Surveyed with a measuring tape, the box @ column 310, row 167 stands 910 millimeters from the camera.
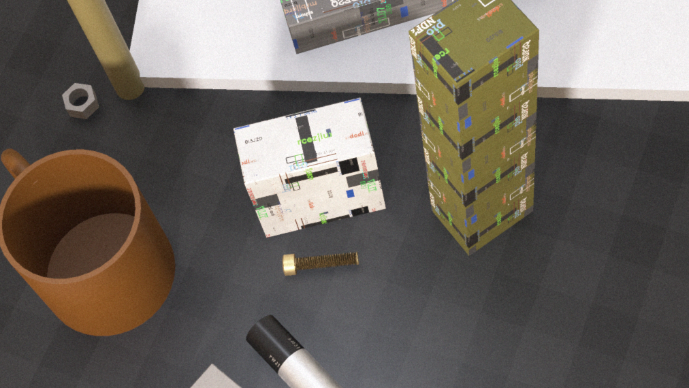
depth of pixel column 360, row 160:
916 millimeters.
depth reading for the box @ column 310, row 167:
910 millimeters.
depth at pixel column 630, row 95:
1002 millimeters.
